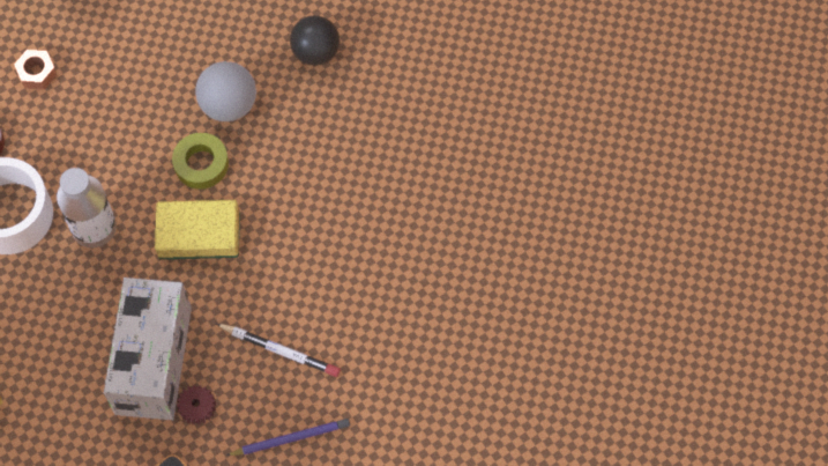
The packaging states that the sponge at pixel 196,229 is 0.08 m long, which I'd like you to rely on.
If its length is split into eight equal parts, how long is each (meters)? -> 0.01 m
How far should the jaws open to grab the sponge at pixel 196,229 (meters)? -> 0.06 m
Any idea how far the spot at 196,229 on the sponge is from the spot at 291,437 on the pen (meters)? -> 0.23 m
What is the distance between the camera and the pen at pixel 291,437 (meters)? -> 1.97 m
